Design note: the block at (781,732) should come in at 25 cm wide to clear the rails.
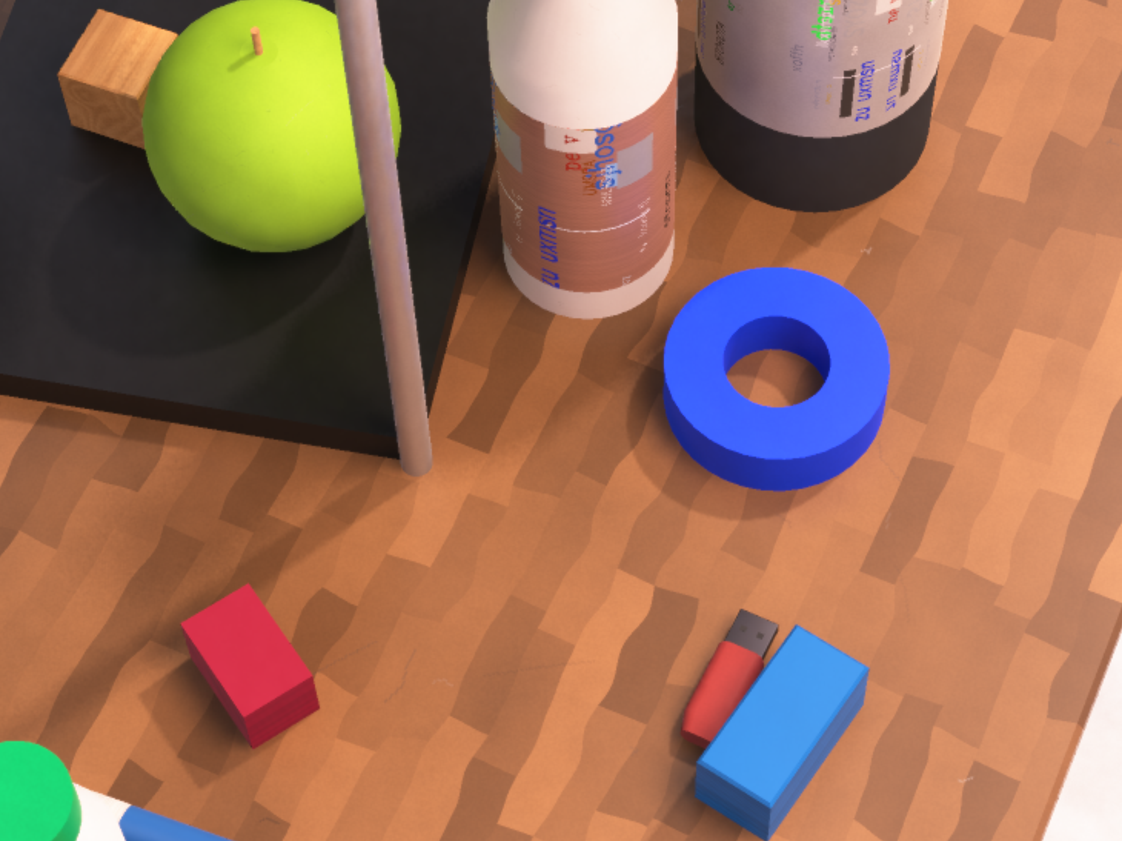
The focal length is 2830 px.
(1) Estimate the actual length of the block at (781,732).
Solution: 6 cm
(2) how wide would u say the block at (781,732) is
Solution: 3 cm
